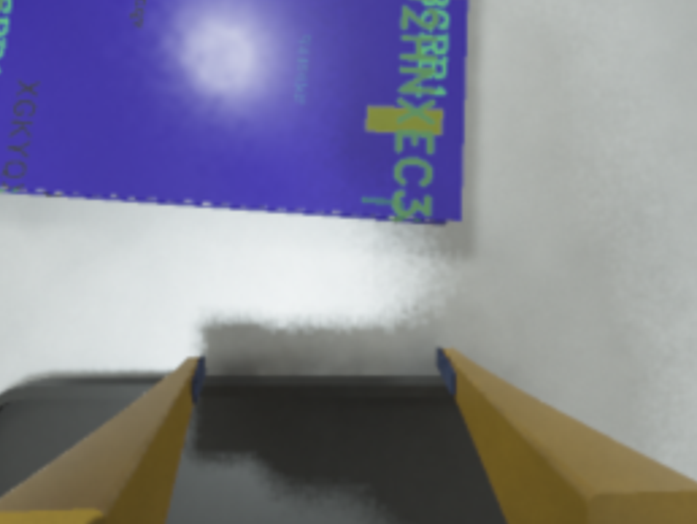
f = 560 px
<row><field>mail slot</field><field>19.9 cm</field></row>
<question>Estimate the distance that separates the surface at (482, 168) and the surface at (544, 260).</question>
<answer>3.3 cm</answer>
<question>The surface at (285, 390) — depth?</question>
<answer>16.9 cm</answer>
